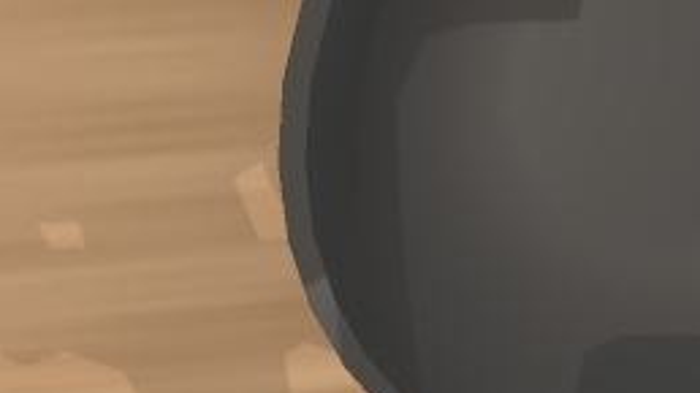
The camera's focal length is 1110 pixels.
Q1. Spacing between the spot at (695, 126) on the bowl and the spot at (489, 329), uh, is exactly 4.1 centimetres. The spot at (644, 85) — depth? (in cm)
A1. 16.2 centimetres

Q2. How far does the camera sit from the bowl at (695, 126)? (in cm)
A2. 16.6 centimetres

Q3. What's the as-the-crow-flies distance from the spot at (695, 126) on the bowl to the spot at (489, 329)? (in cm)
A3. 4.1 centimetres

